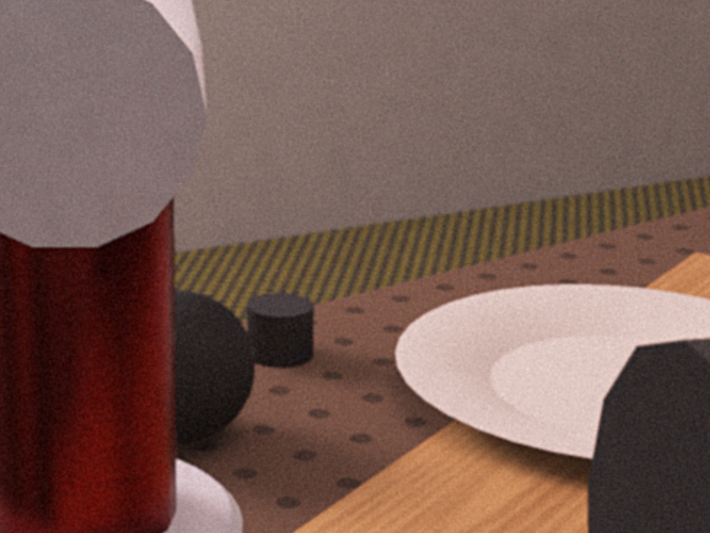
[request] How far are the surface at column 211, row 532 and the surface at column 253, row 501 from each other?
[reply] 4.1 in
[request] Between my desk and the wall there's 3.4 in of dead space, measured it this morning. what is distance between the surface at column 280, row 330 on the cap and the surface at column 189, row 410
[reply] 4.6 in
